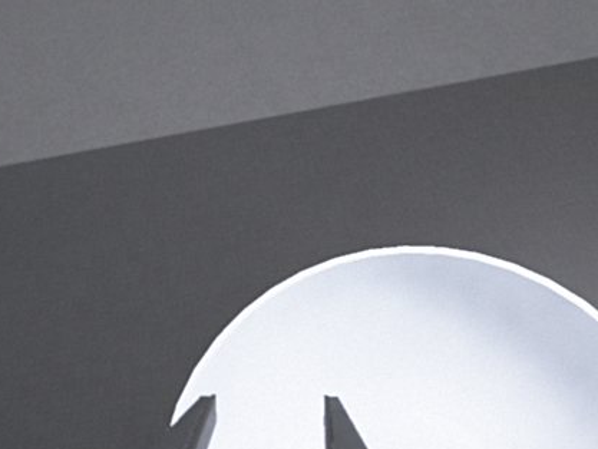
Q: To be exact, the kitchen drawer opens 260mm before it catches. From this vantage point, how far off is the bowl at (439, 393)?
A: 253mm
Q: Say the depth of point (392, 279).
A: 256mm
